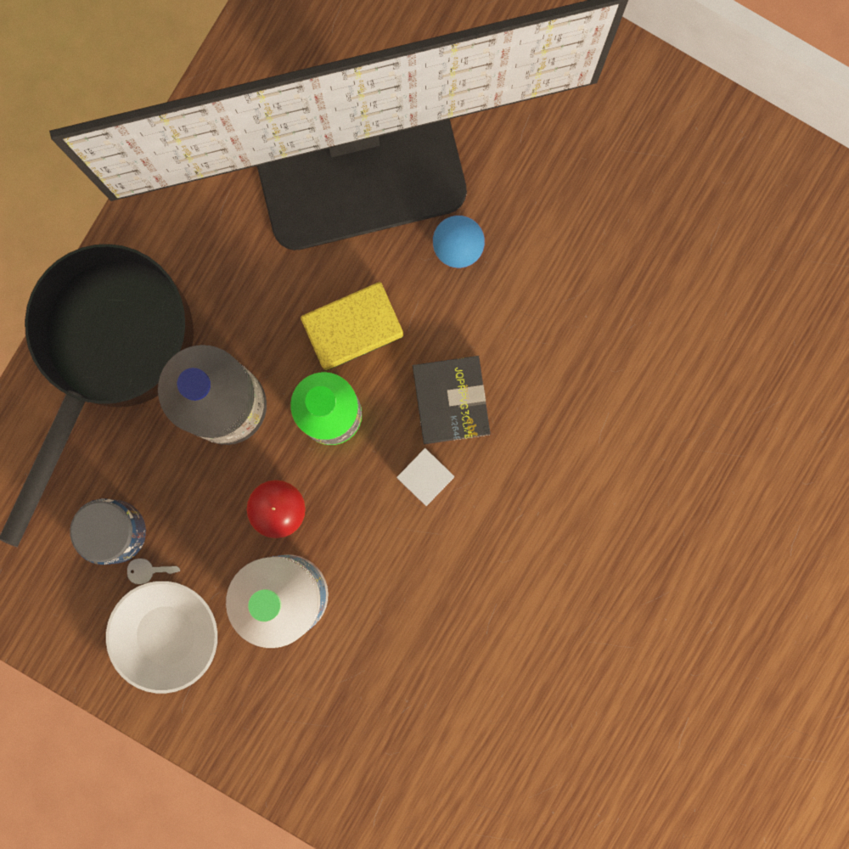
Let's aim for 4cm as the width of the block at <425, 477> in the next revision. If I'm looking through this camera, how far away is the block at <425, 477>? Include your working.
Real span ≈ 4.3 cm
Edge pixels: (411, 463), (440, 491)
Span in pixels = √((440 - 411)² + (491 - 463)²) = 40 px
Focal length ≈ 1940 px
Depth = focal length · real span / span in pixels = 1940 · 4.3 / 40 = 208.6 cm
